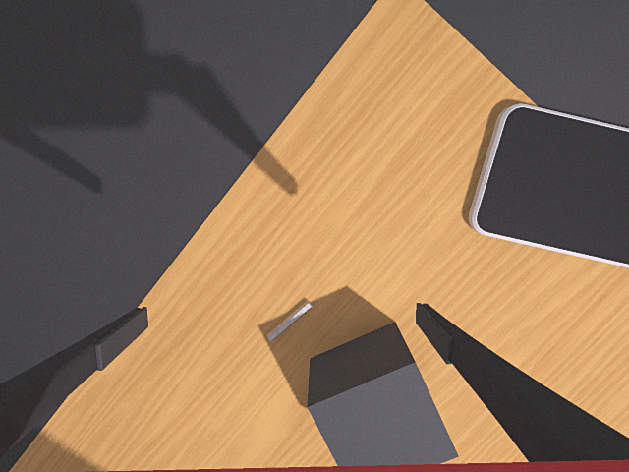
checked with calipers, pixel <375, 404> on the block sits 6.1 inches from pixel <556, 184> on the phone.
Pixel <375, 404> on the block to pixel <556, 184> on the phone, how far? 6.1 inches
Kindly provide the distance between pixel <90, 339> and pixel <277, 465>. 7.6 inches
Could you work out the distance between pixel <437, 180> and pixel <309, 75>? 3.7 inches
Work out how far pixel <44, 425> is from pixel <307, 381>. 7 inches
